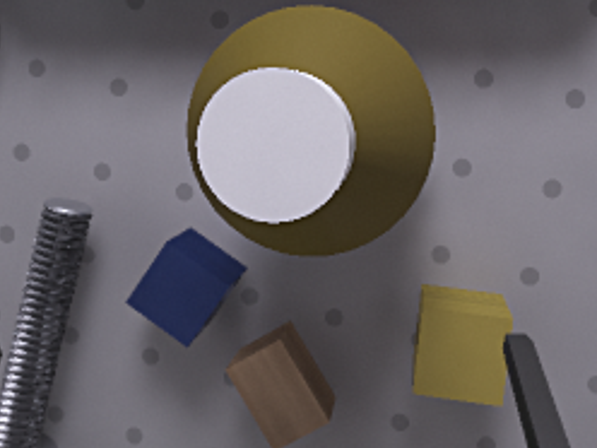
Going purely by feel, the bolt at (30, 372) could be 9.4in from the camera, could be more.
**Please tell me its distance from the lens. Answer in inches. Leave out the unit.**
11.9

